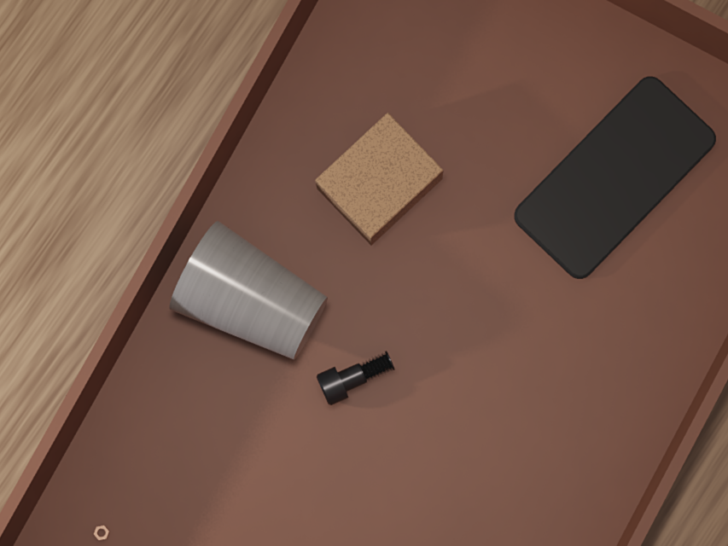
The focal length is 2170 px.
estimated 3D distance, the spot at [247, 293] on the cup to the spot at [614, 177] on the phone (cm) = 29
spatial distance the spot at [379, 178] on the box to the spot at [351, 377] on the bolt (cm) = 14
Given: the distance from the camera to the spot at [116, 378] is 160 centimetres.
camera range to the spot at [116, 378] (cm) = 160
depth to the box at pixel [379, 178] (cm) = 157
